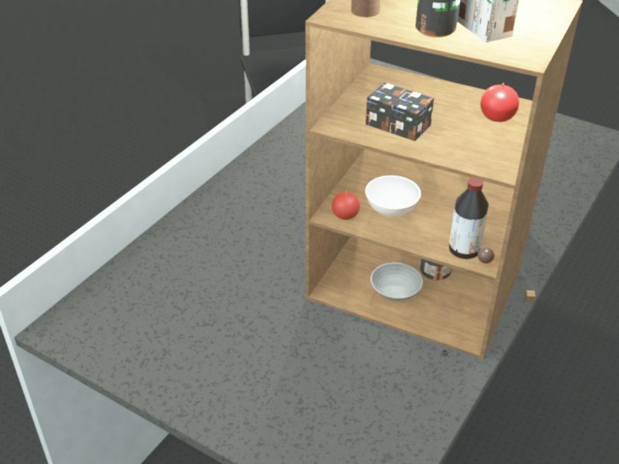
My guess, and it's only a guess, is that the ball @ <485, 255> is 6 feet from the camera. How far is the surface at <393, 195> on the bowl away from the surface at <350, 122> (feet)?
0.8
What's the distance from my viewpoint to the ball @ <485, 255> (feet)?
5.4
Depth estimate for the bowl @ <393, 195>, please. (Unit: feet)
6
